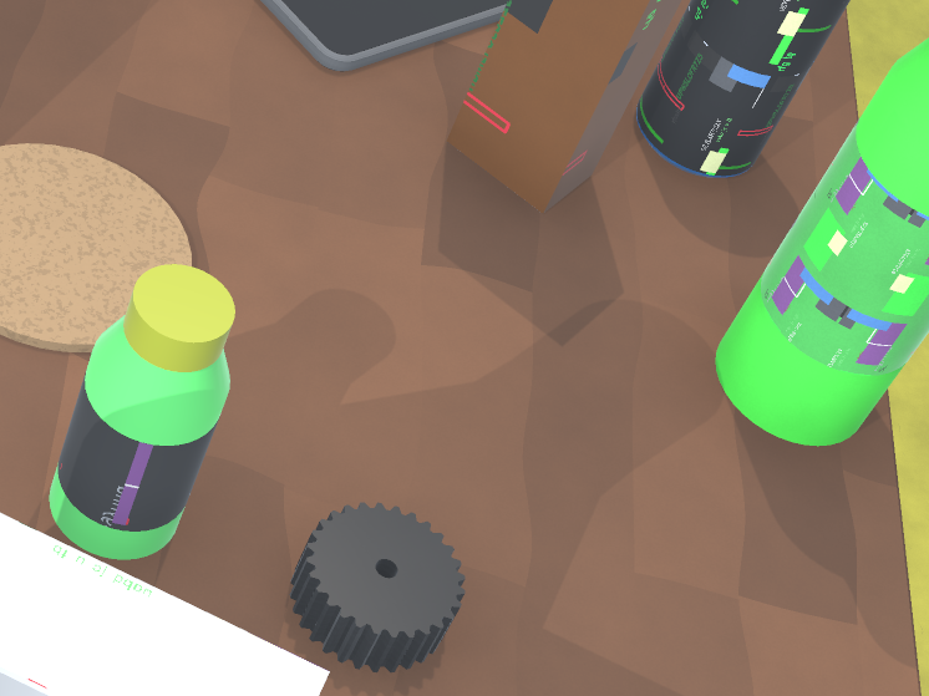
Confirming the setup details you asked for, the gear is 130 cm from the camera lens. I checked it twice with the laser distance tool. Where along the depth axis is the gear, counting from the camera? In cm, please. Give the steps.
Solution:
Distance from the camera ~ 130.0 cm (as stated)
There's nothing to calculate: the depth is 130.0 cm.
